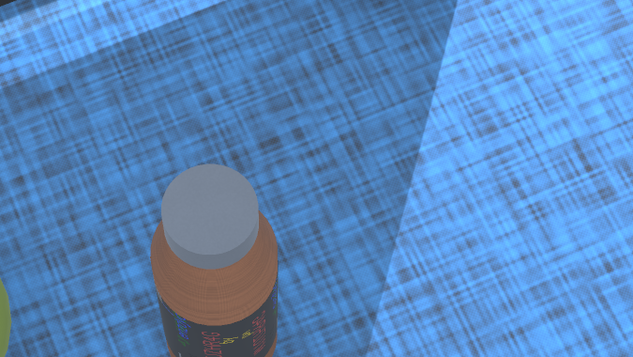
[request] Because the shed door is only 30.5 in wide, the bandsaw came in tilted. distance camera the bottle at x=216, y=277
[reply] Around 20.6 in.
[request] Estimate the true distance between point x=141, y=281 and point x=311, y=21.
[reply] Around 5.1 in.
